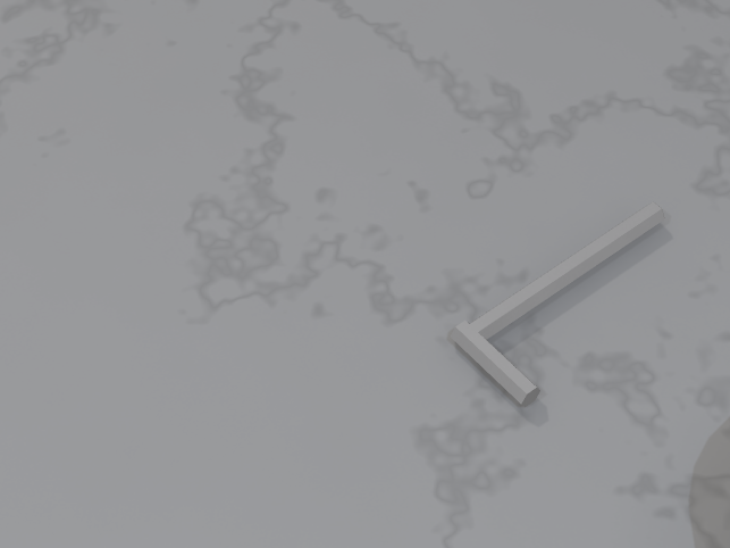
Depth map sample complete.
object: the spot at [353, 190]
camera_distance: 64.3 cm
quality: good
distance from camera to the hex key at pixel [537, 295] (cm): 60.3
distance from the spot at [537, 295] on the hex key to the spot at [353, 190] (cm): 8.4
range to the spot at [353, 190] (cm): 64.3
